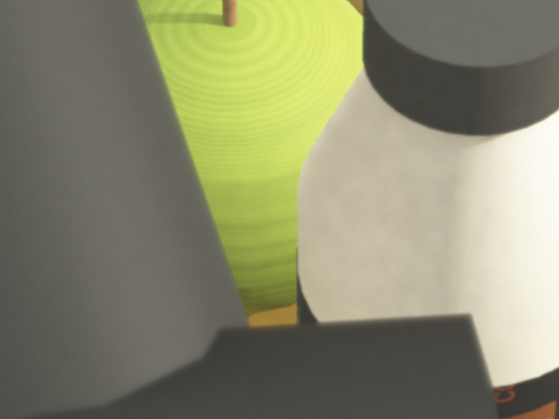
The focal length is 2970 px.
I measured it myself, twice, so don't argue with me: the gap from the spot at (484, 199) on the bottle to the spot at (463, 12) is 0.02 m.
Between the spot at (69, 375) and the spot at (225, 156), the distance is 0.186 m.
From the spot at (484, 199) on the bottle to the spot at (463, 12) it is 0.02 m.
